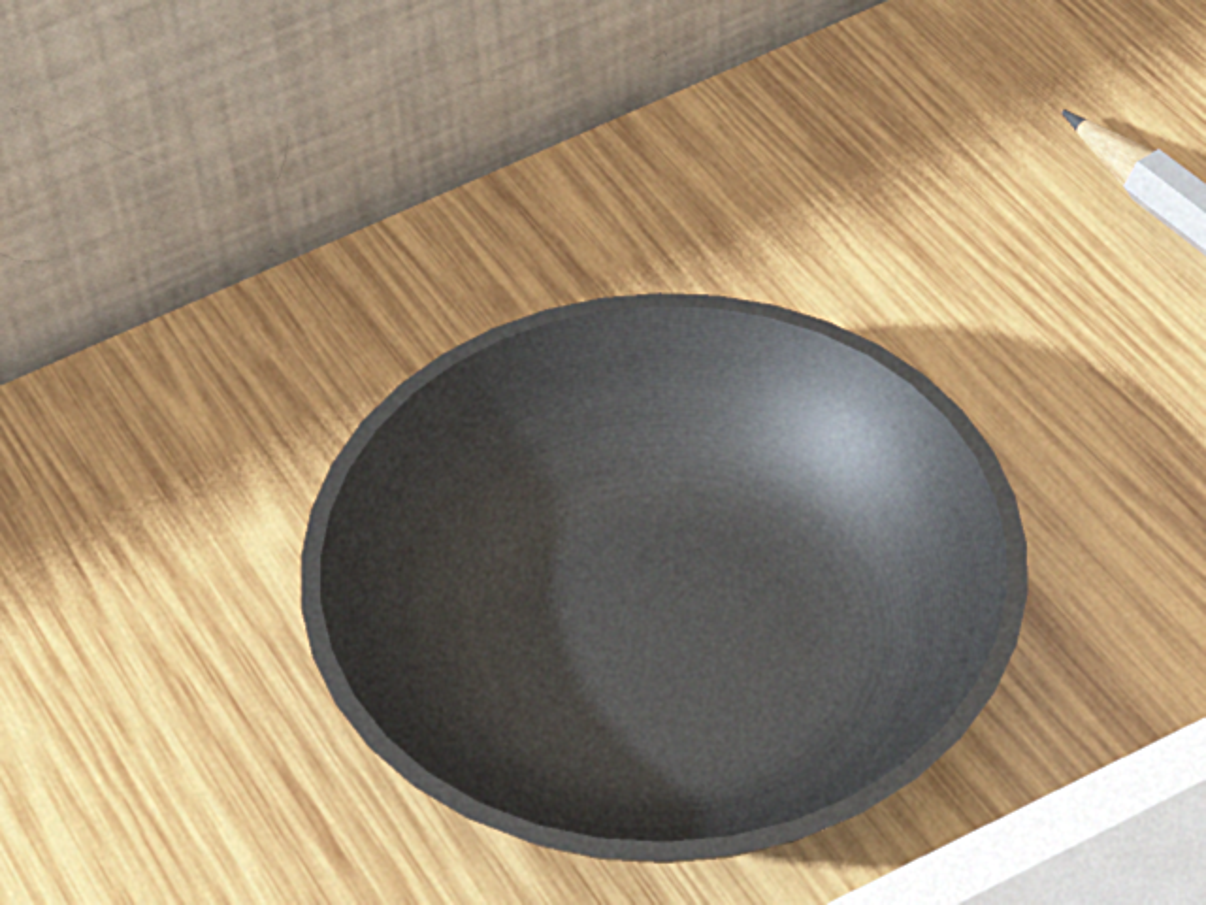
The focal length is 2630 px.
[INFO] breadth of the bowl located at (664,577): 10.6 centimeters
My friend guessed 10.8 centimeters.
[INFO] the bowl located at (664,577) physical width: 10.6 centimeters
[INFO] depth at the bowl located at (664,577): 41.1 centimeters
